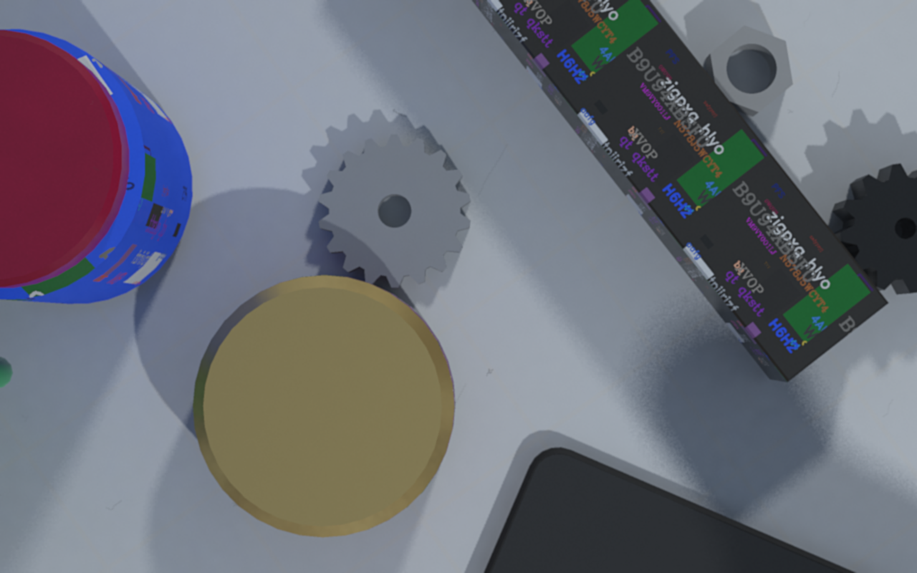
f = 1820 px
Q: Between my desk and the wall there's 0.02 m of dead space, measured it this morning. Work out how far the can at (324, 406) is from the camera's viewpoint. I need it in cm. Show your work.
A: True size ≈ 8.4 cm
Edges: (197, 371), (449, 440)
Apparent size = √((449 - 197)² + (440 - 371)²) = 261 px
Depth = focal length · true size / apparent size = 1820 · 8.4 / 261 = 58.6 cm
